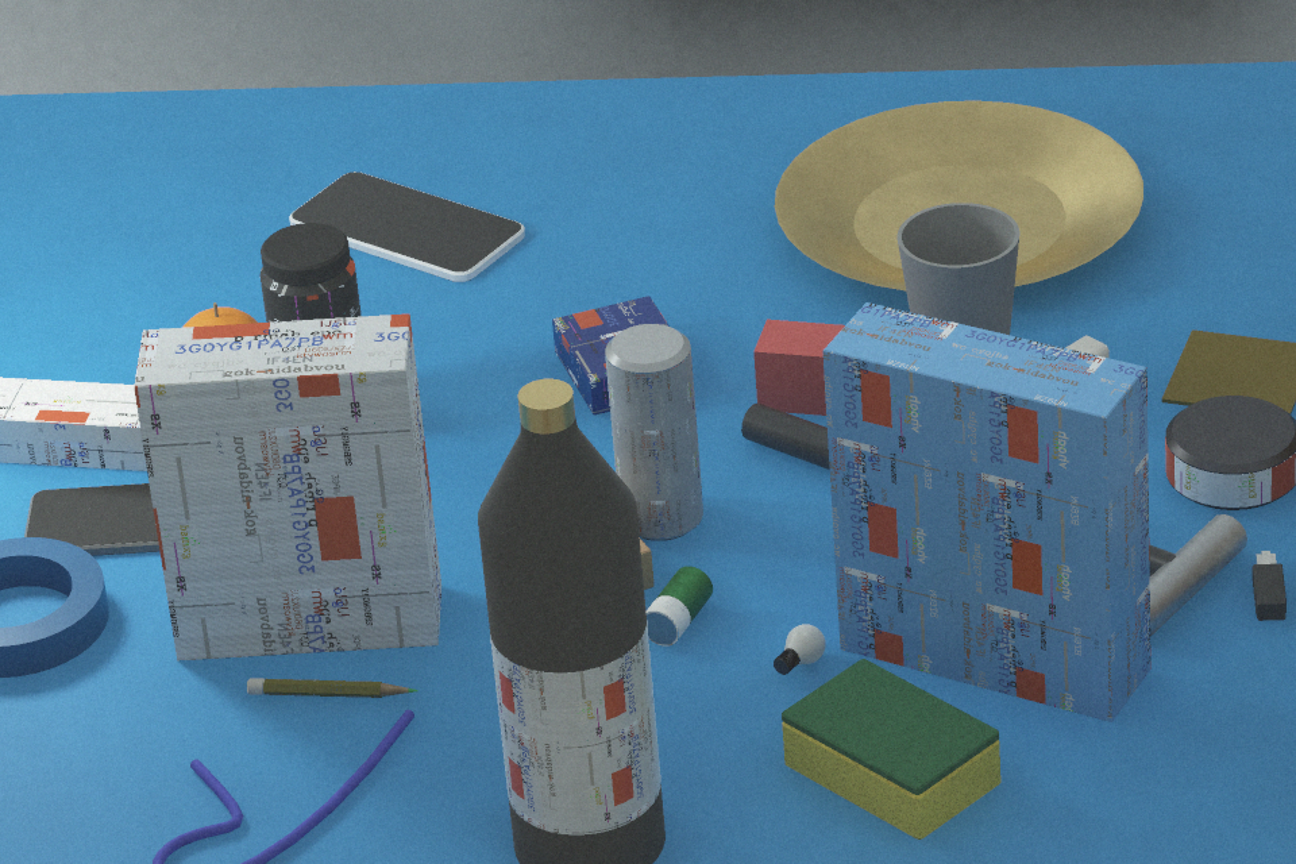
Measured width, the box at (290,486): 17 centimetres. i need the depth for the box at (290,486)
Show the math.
Actual span ≈ 17.0 cm (your figure)
Endpoints: (151, 496), (429, 479)
Span in pixels = √((429 − 151)² + (496 − 479)²) = 279 px
Focal length ≈ 4680 px
Depth = focal length × actual span ÷ span in pixels = 4680 × 17.0 ÷ 279 = 285.2 cm
